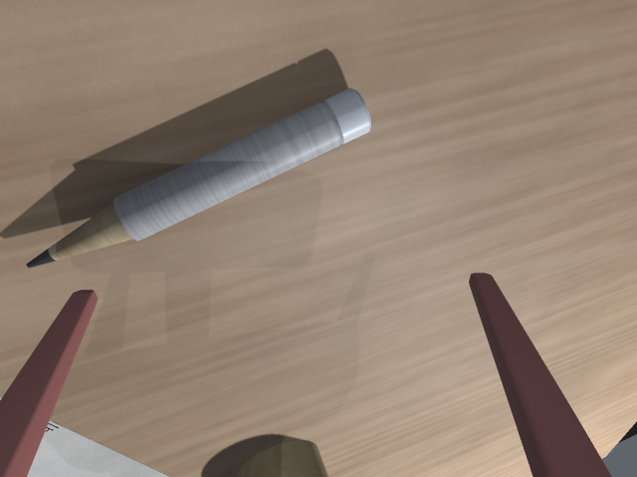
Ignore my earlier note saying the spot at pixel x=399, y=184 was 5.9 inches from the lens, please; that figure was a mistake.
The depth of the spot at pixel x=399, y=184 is 6.4 inches.
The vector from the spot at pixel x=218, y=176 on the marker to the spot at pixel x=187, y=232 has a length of 1.2 inches.
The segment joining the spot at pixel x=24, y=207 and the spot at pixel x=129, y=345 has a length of 2.6 inches.
